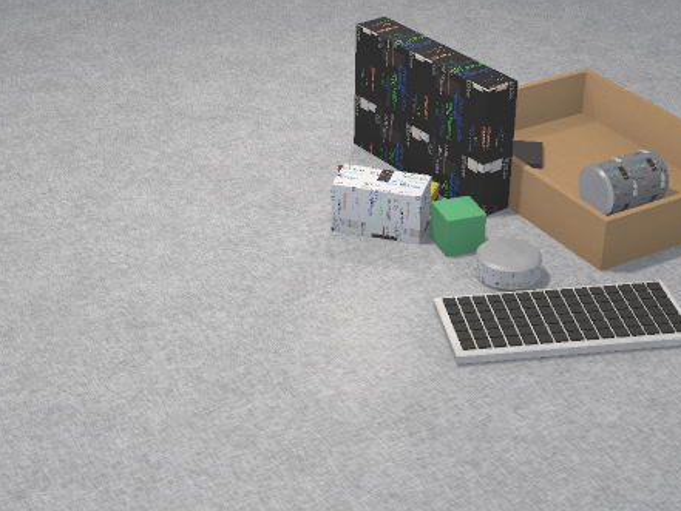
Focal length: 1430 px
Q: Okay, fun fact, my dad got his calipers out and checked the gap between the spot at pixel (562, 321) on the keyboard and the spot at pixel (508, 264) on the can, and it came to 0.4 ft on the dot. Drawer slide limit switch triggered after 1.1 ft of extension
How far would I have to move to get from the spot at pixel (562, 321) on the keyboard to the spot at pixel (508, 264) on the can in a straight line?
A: 0.4 ft
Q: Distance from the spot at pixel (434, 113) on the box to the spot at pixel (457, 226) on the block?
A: 0.7 ft
